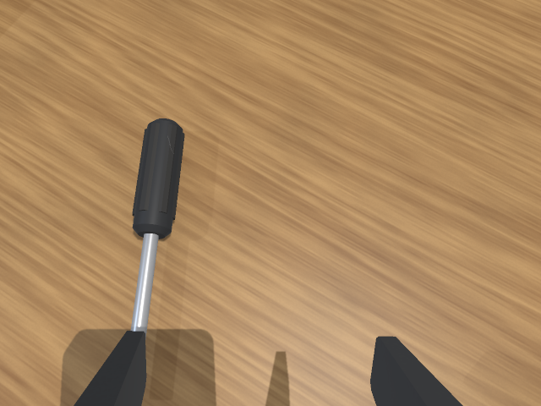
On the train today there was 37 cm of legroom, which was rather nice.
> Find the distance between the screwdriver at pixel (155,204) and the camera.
23.3 cm
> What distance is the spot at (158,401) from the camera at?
22 cm
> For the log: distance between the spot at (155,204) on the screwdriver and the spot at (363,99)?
13.9 cm
